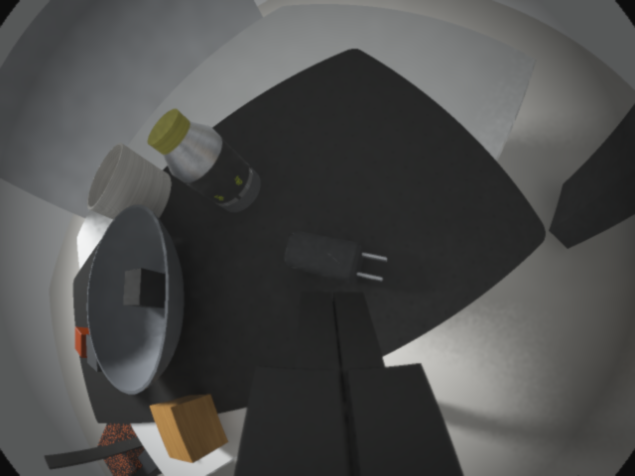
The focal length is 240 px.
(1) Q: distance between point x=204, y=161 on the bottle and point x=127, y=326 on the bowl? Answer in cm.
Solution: about 22.3 cm
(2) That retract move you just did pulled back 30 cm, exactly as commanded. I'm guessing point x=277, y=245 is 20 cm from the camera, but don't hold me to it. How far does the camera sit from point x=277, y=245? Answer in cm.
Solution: about 18.4 cm
